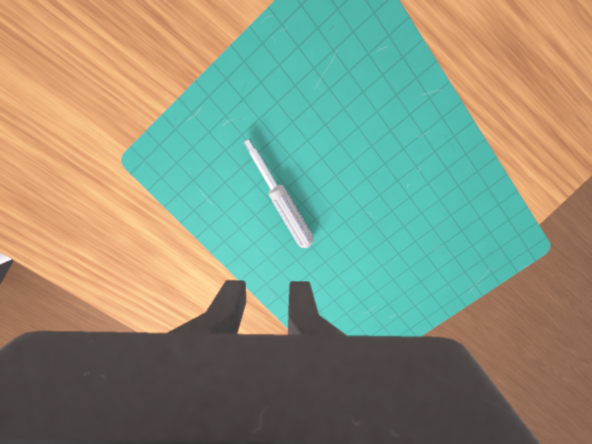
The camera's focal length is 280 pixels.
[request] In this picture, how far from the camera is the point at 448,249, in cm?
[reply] roughly 29.7 cm
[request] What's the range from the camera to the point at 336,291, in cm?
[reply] roughly 30.9 cm
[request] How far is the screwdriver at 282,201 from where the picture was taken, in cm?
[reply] roughly 26.2 cm
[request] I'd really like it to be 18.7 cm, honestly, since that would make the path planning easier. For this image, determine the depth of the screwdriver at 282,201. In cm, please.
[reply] roughly 26.2 cm
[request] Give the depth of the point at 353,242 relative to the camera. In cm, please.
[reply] roughly 29.3 cm
